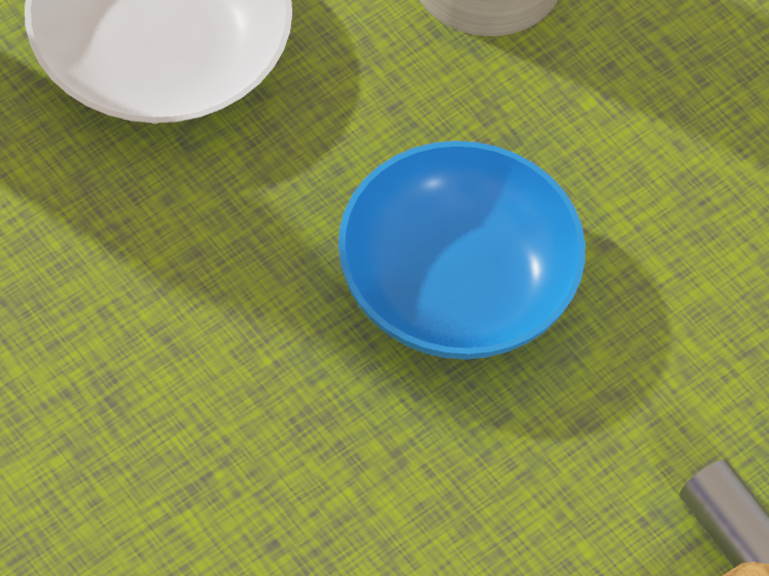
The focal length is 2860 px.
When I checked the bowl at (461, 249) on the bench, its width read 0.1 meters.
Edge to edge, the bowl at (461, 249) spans 0.1 meters.
